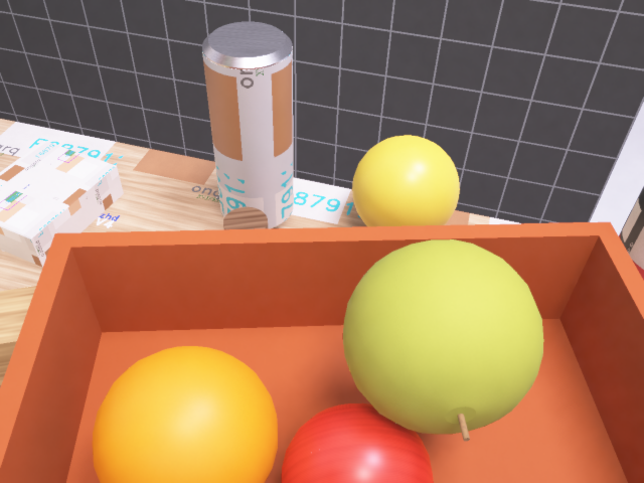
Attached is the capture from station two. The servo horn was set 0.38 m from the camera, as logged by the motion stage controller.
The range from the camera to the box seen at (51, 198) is 0.42 m.
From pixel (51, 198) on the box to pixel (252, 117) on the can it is 0.155 m.
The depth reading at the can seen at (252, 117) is 0.372 m.
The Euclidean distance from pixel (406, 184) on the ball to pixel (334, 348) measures 0.11 m.
